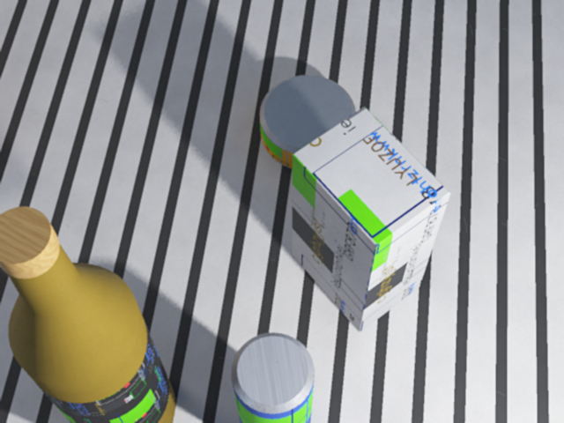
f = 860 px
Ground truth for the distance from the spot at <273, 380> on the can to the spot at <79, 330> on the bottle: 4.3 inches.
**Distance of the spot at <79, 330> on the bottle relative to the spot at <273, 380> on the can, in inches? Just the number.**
4.3

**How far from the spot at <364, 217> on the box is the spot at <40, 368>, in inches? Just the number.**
7.1

